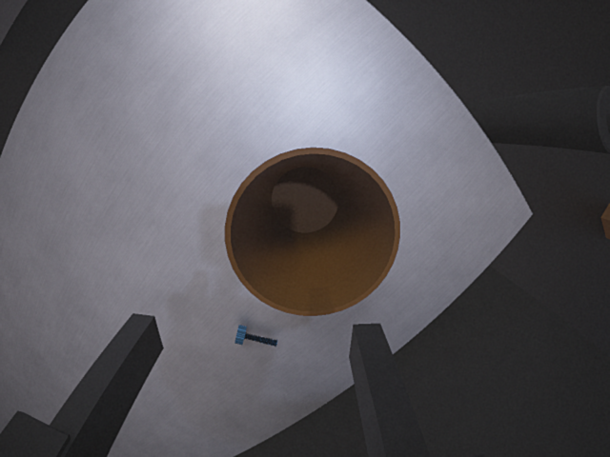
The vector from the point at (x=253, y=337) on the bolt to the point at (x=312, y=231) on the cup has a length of 11.8 centimetres.
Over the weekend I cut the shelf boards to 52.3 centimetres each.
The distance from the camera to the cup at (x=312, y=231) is 25.2 centimetres.
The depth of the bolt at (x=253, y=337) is 27.1 centimetres.
